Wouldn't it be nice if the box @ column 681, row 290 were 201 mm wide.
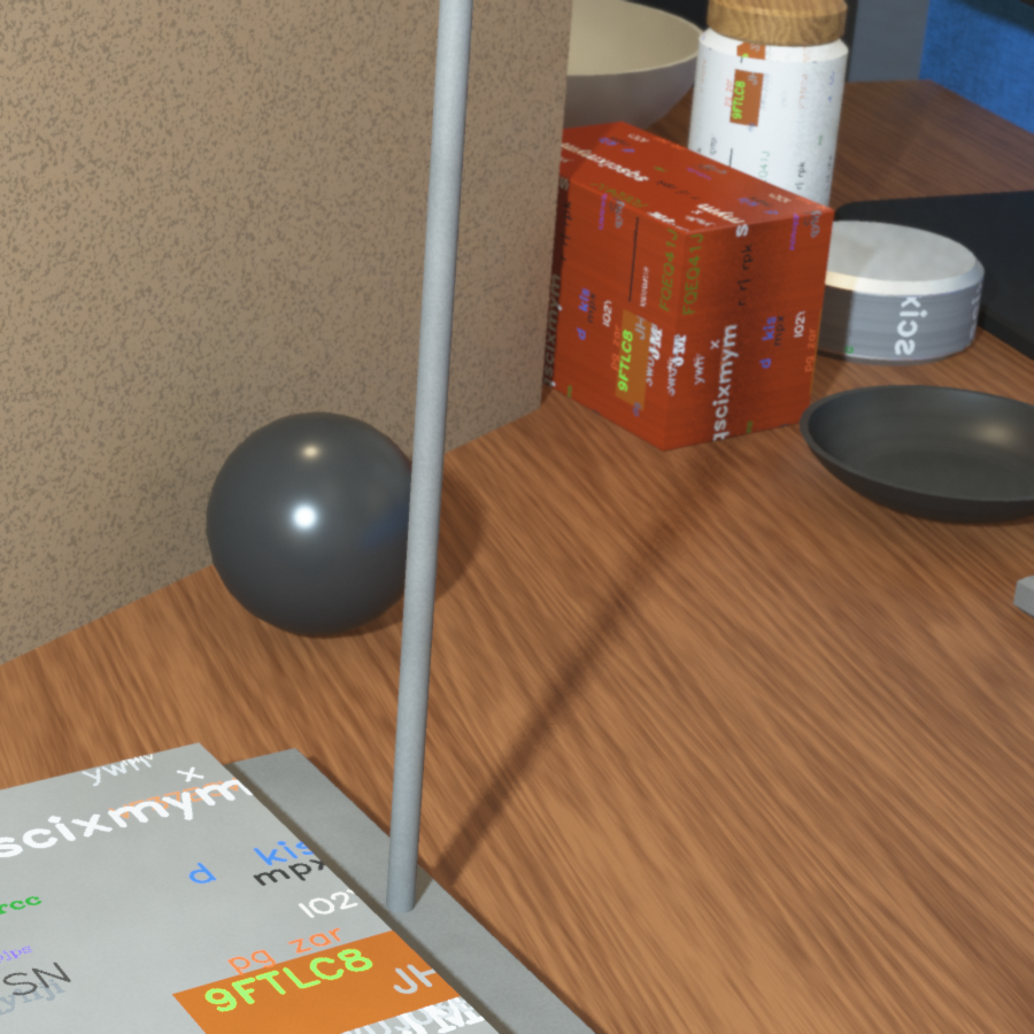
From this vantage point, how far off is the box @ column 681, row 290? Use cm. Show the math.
Real span ≈ 10.0 cm
Edge pixels: (550, 275), (821, 308)
Apparent span = sqrt((821 - 550)^2 + (308 - 275)^2) = 273 px
Focal length ≈ 2540 px
Depth = focal length * real span / apparent span = 2540 * 10.0 / 273 = 93.0 cm
